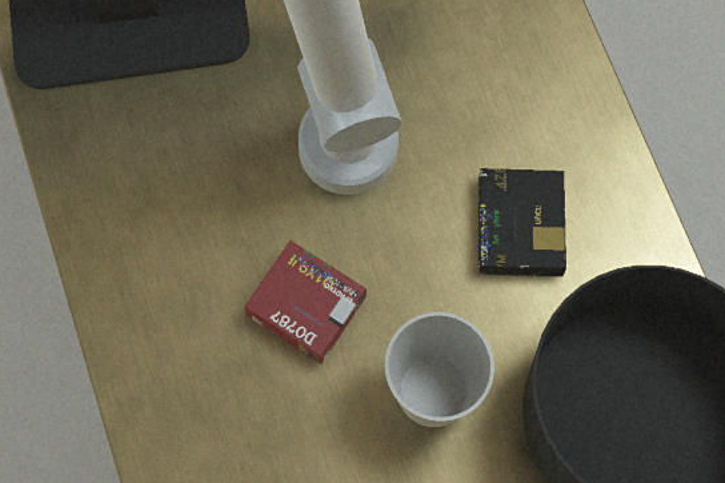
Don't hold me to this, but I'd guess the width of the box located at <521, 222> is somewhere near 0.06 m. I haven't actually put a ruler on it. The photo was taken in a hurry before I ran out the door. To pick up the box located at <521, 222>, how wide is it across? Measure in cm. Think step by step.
Distance ≈ 159.1 cm
Opposite edges: (479, 222), (564, 222)
Apparent size = 564 - 479 = 85 px
Focal length ≈ 1810 px
Real size = distance × apparent size / focal length = 159.1 × 85 / 1810 = 7.5 cm
